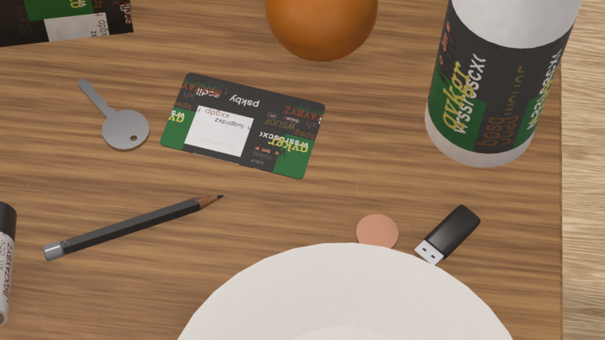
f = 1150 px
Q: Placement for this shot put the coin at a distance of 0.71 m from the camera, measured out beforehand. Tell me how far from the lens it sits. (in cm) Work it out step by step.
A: Distance = 71.0 cm (from the question)
No estimate is needed, so the answer is 71.0 cm.
